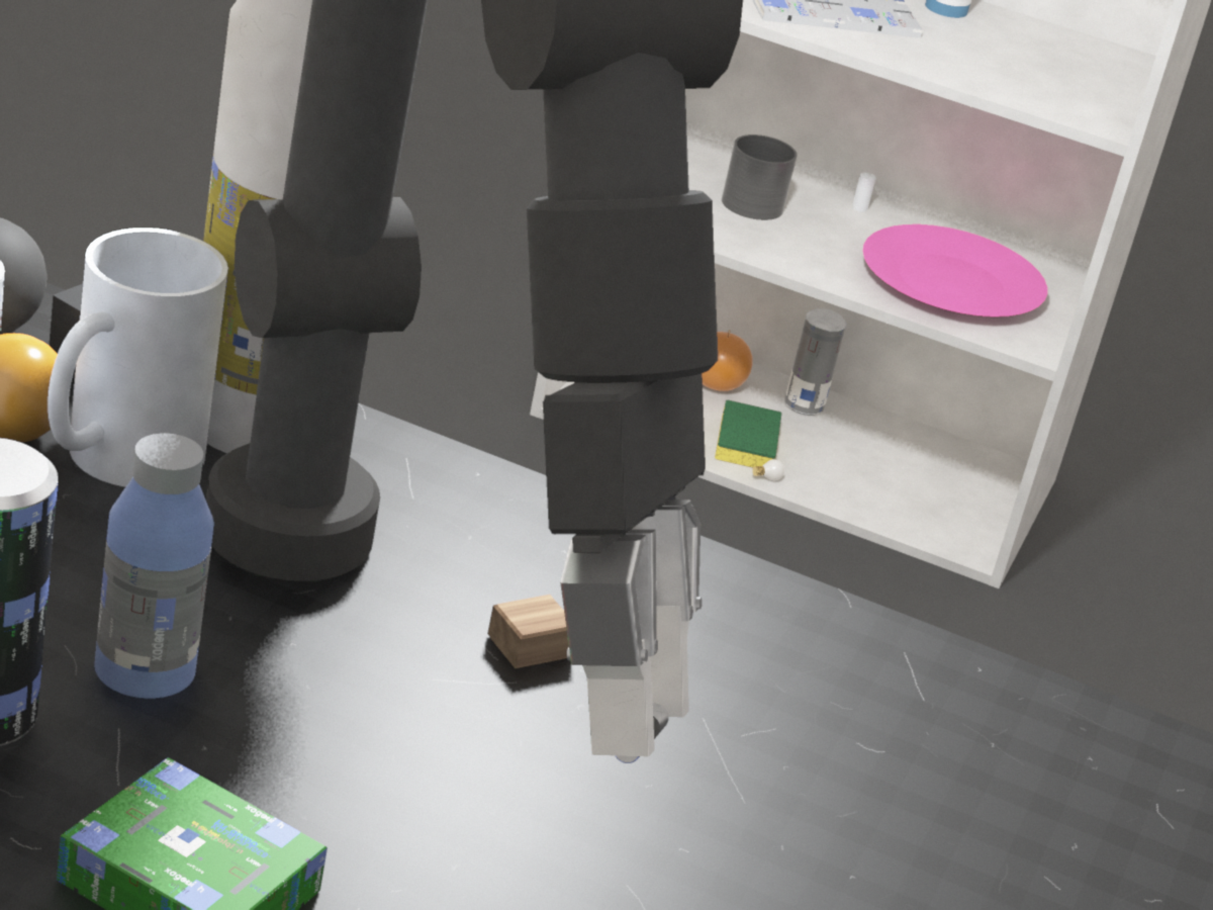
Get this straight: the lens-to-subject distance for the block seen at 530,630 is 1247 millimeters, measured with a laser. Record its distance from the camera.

1247 millimeters

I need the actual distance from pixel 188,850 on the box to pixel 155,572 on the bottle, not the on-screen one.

142 millimeters

